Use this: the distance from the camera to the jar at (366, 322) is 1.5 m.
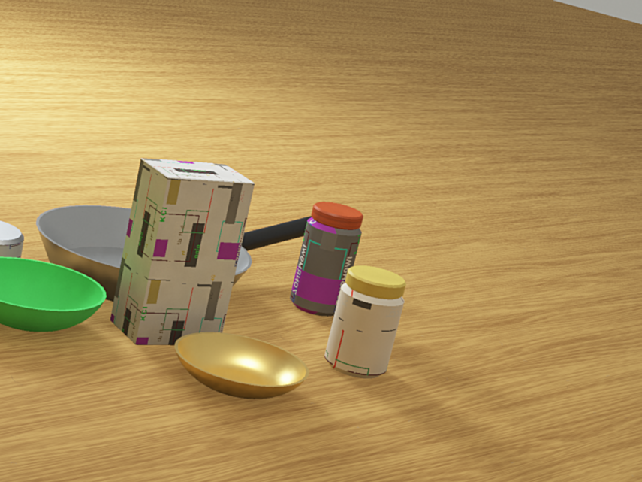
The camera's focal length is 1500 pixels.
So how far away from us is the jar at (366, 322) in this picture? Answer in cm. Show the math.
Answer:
Distance = 150.0 cm (your figure)
So the depth is 150.0 cm.
